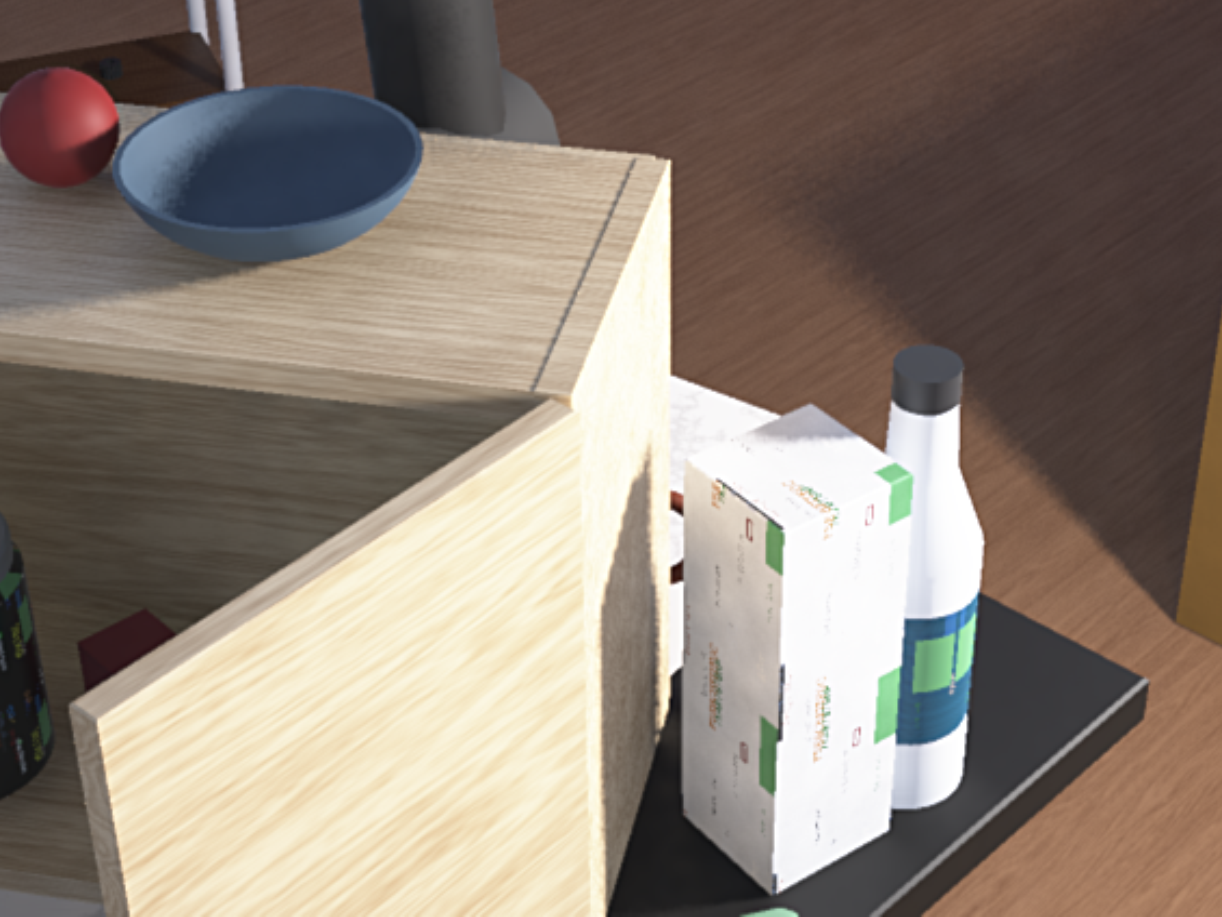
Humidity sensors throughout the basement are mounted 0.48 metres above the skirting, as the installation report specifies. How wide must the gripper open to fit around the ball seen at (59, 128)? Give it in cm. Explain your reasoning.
Distance ≈ 99.8 cm
Edges: (7, 93), (109, 161)
Size in the image = √((109 − 7)² + (161 − 93)²) = 123 px
Focal length ≈ 2440 px
Physical size = distance × size in the image / focal length = 99.8 × 123 / 2440 = 5.0 cm
